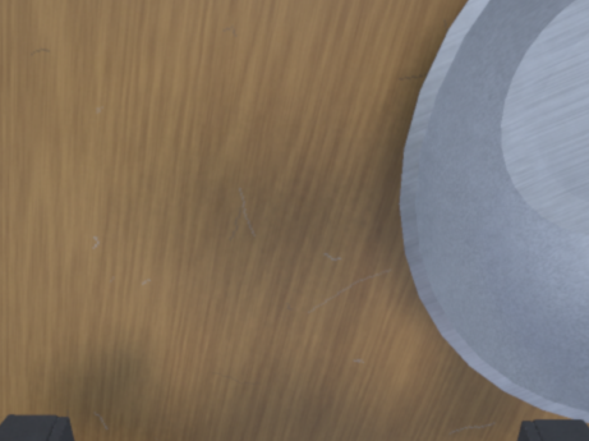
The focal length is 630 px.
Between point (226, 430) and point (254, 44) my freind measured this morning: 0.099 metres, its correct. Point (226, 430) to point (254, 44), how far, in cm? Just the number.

9.9

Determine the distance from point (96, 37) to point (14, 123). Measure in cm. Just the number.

2.5

